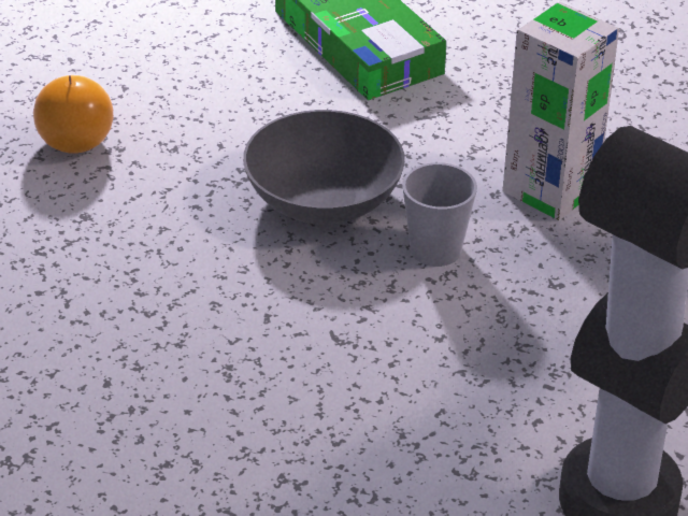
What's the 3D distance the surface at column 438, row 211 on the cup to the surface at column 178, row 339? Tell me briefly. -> My estimate is 0.27 m.
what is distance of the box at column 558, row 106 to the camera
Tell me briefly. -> Close to 1.82 m.
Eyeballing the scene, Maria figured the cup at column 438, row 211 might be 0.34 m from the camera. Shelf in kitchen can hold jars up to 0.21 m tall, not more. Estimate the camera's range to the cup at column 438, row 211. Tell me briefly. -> Around 1.78 m.
